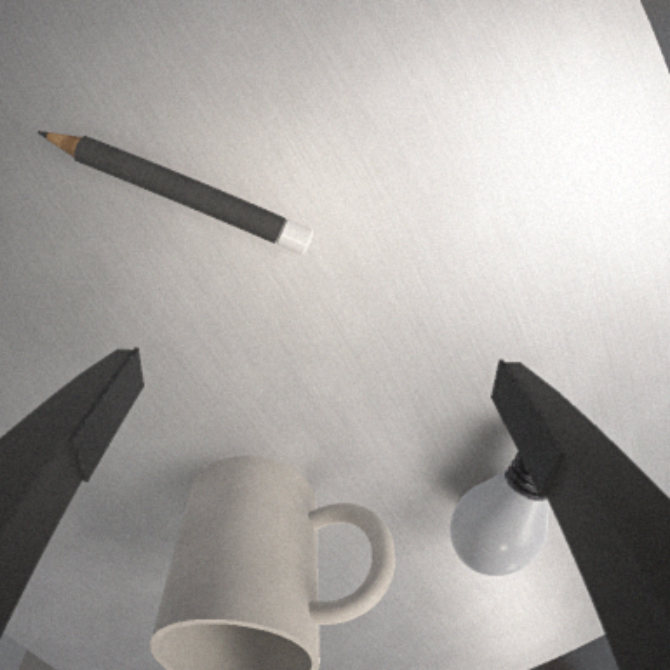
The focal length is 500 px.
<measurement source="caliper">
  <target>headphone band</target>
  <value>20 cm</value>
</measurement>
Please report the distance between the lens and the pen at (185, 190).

roughly 17.3 cm

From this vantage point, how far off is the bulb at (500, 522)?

roughly 21.4 cm

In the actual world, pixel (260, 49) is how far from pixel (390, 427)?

roughly 17.6 cm

